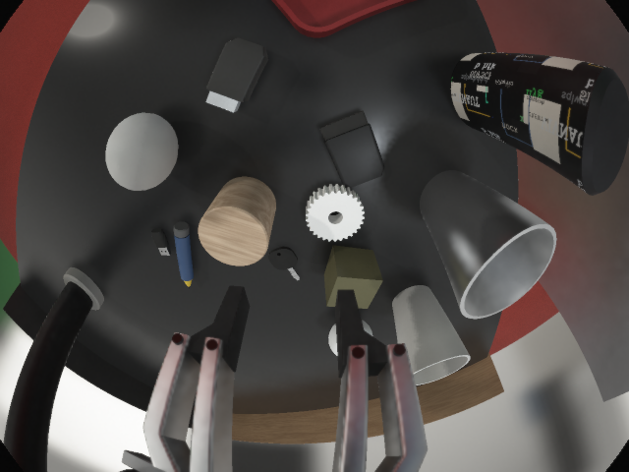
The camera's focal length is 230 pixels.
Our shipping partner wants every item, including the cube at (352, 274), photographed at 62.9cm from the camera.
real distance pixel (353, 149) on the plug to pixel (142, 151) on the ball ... 14.2cm
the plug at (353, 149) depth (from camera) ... 15.7cm
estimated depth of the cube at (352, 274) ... 19cm
